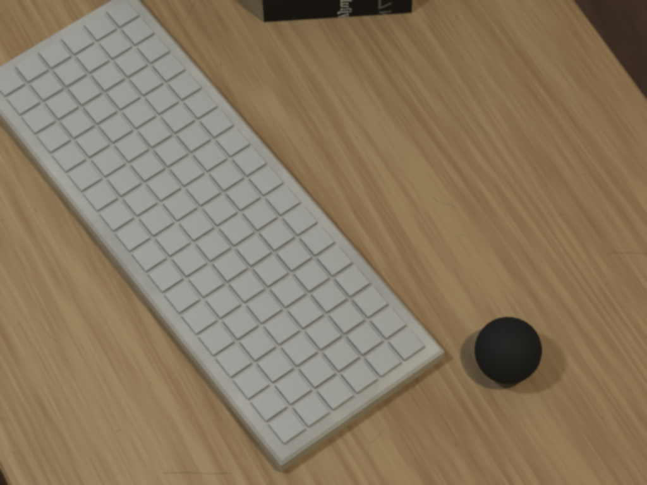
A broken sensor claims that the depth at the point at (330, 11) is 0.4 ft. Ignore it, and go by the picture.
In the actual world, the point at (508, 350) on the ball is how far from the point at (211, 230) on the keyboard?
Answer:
about 0.7 ft
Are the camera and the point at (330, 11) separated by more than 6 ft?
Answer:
no
